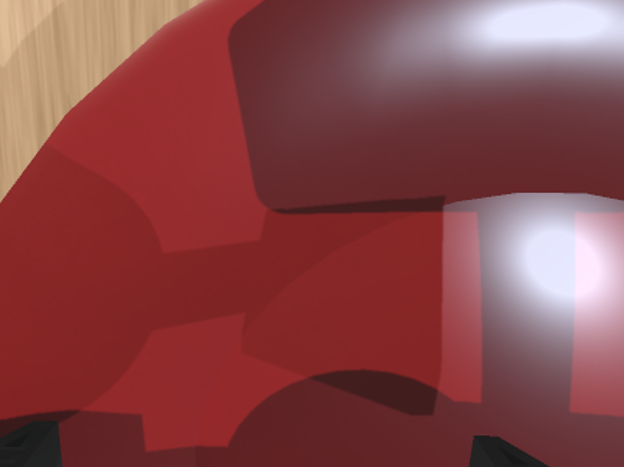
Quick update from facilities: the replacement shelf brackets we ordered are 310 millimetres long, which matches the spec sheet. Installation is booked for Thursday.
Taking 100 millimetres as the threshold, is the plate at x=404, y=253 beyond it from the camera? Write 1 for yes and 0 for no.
1
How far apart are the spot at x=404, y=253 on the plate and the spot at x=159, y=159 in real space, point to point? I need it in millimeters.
51 millimetres
